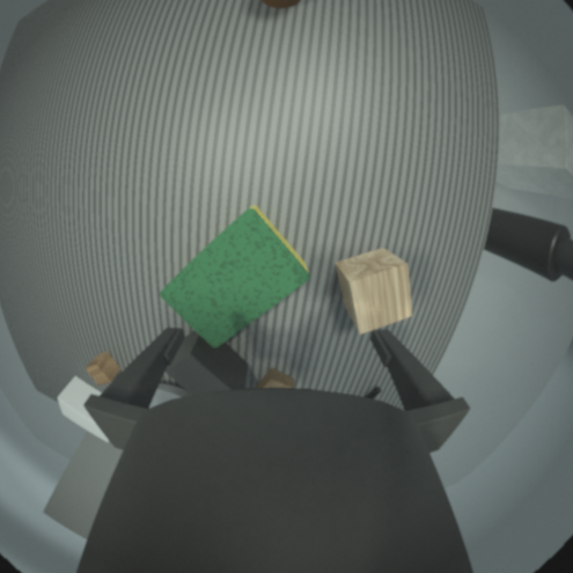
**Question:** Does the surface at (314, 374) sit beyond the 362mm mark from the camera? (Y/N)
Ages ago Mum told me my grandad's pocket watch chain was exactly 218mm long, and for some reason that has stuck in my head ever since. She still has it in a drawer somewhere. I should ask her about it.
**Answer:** N

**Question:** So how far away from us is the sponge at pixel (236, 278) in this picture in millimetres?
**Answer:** 185

